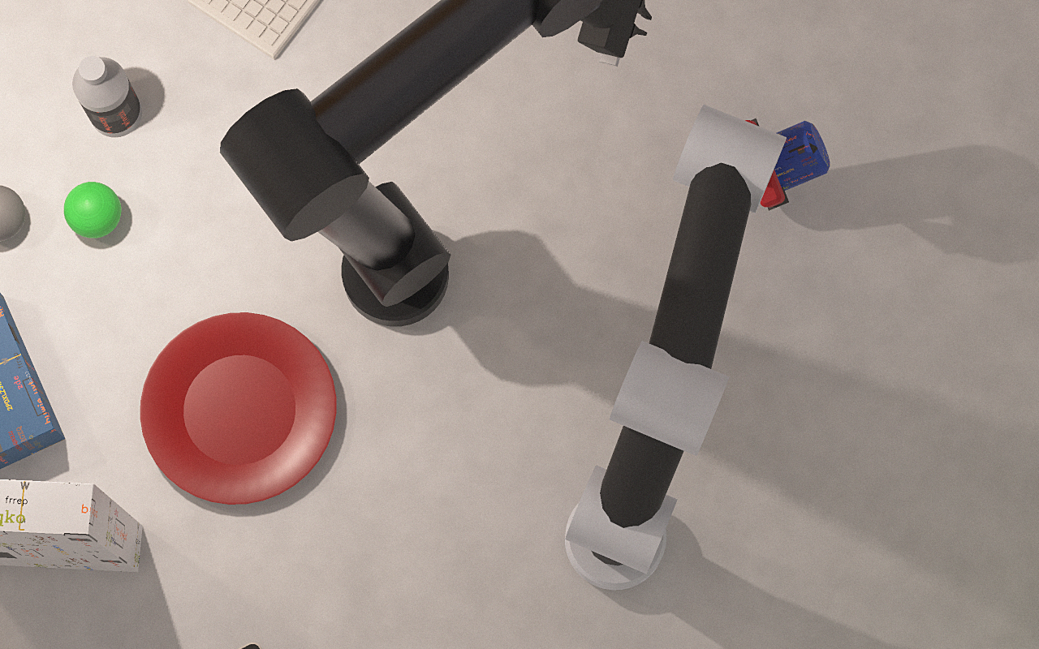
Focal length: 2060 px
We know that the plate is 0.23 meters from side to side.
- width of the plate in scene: 0.23 meters
